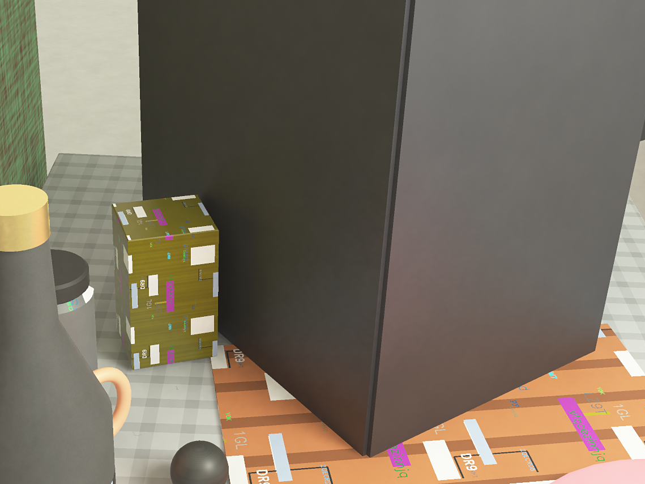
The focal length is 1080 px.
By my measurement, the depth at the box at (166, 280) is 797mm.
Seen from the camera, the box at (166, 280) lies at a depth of 797mm.
